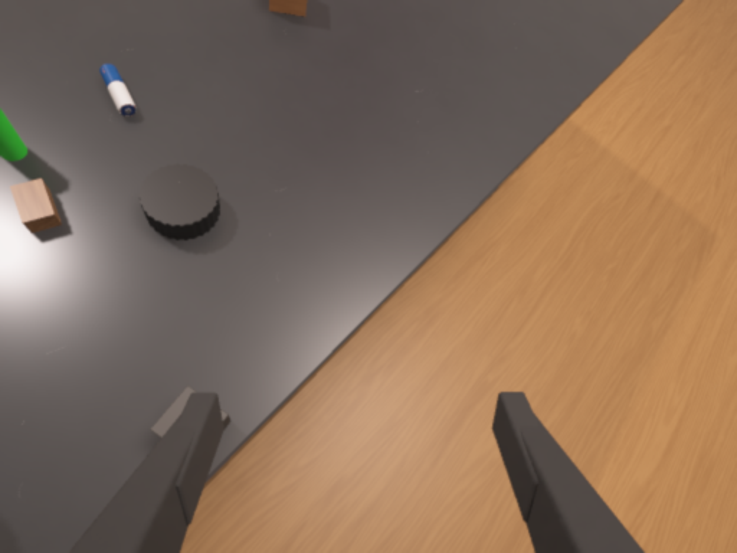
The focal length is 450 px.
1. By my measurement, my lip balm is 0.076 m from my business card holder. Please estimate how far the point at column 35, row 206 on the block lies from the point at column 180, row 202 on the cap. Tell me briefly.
Somewhere around 0.1 m.
